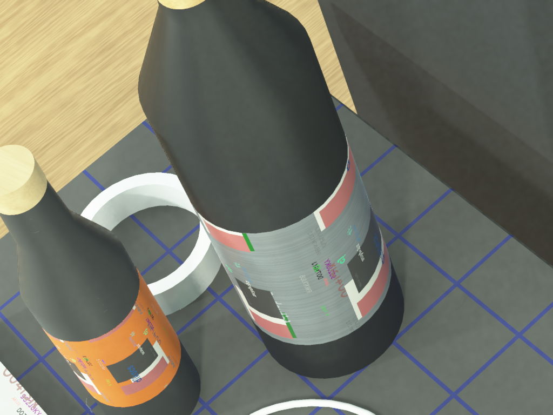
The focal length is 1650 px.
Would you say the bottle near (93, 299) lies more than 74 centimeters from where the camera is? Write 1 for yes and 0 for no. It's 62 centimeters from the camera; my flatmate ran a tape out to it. 0
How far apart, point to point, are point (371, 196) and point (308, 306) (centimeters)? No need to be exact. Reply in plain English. 11 centimeters
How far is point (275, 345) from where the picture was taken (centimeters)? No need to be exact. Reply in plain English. The depth is 69 centimeters.
